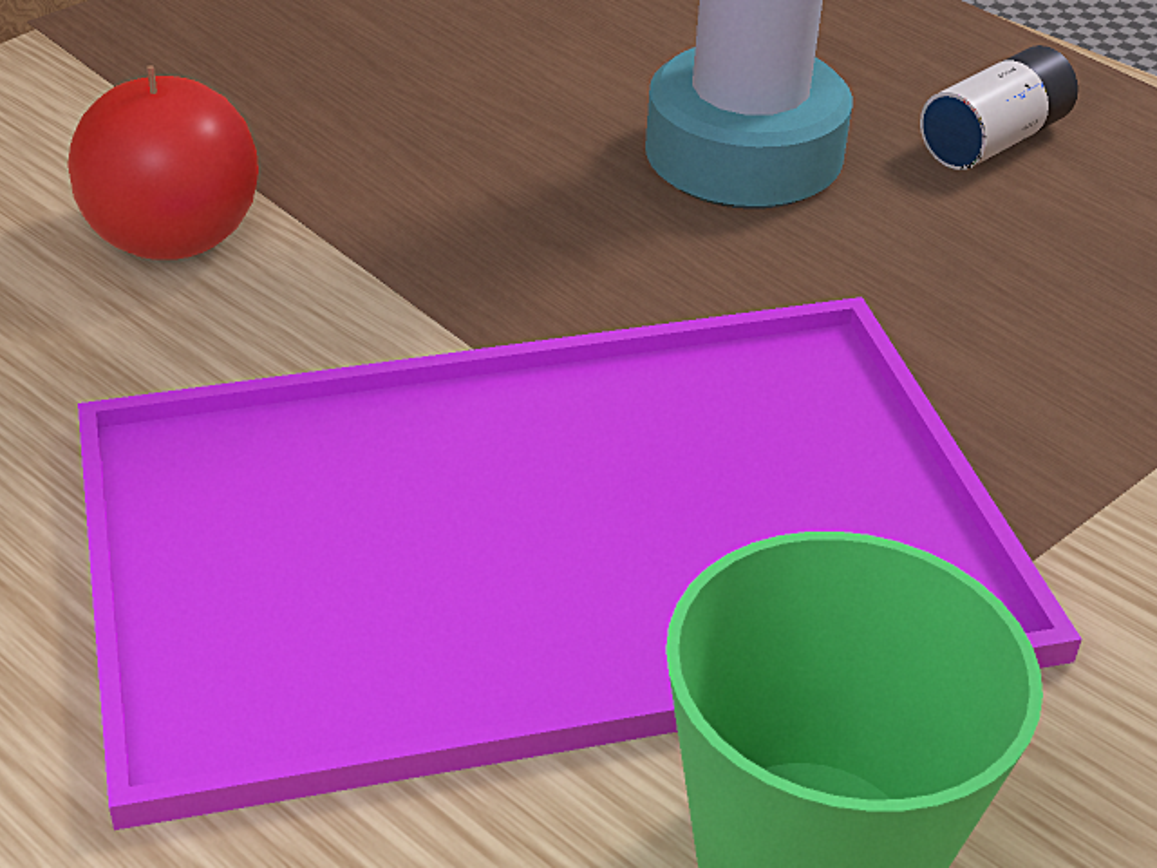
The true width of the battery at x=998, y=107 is 1.2 in.
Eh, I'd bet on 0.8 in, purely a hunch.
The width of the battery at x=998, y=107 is 1.2 in.
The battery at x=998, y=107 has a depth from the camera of 28 in.
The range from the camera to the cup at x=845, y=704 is 18.9 in.
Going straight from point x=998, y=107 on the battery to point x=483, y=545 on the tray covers 12 in.
